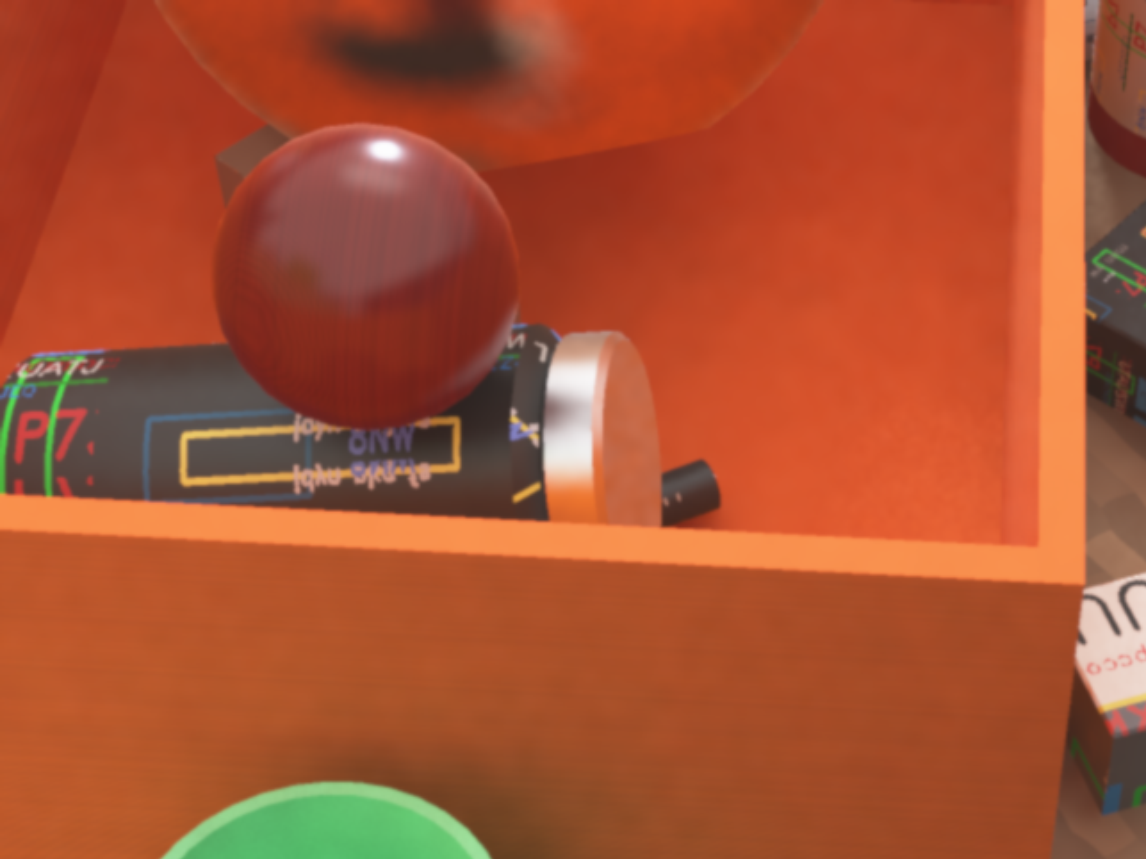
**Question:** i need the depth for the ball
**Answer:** 56 cm

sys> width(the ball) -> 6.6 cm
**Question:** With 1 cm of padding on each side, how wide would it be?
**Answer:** 8.6 cm

